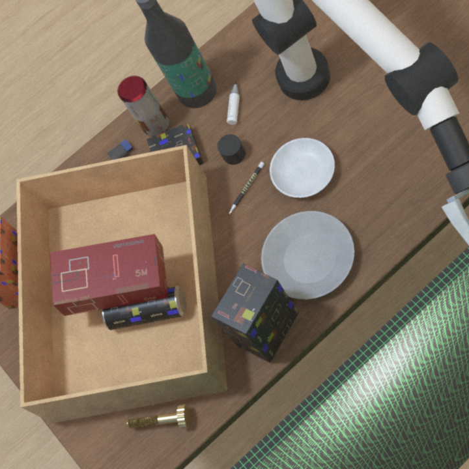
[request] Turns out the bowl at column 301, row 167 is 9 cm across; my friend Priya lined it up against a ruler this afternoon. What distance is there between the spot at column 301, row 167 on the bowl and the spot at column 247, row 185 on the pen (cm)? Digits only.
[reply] 8
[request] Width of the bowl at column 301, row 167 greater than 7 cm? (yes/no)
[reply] Yes
